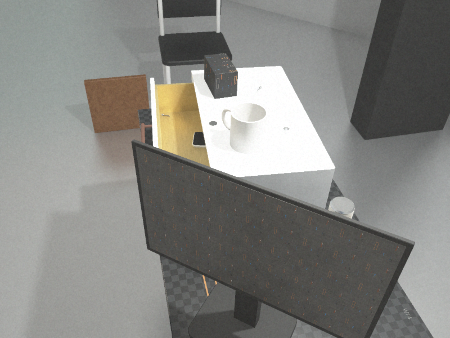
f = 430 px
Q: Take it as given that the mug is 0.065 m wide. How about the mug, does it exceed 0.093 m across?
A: no
